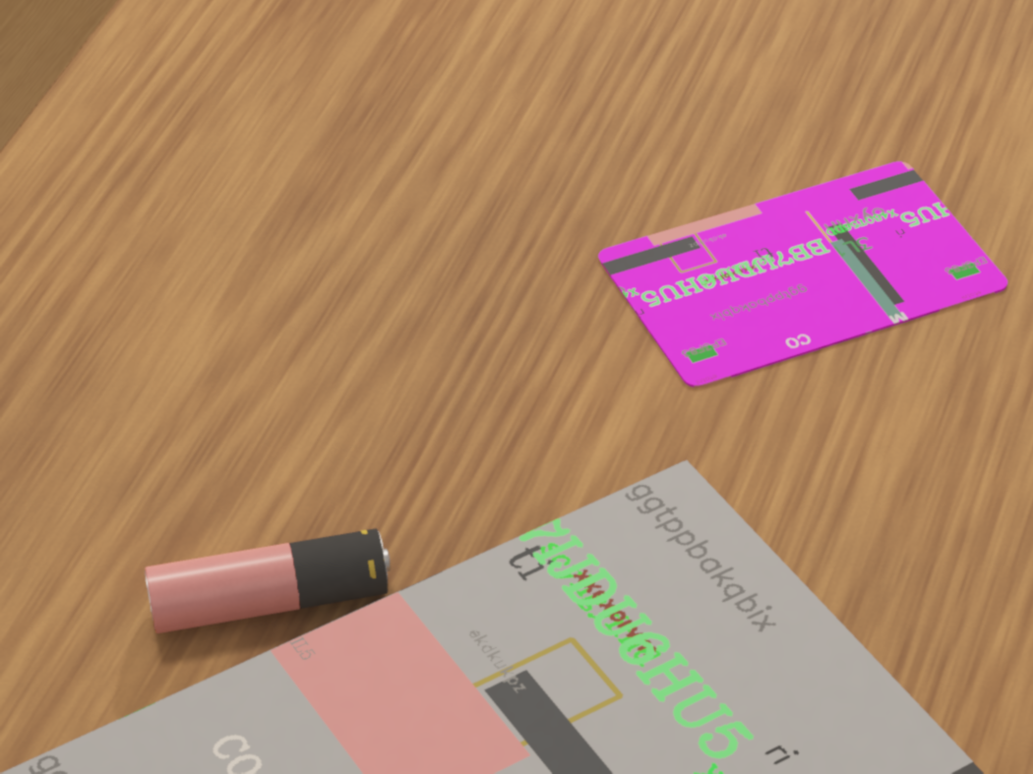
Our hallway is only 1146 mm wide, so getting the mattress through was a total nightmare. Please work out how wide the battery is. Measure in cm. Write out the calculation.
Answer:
Depth ≈ 63.5 cm
Endpoints: (263, 547), (275, 612)
Size in the image = √((275 - 263)² + (612 - 547)²) = 66 px
Focal length ≈ 3000 px
True size = depth · size in the image / focal length = 63.5 · 66 / 3000 = 1.4 cm
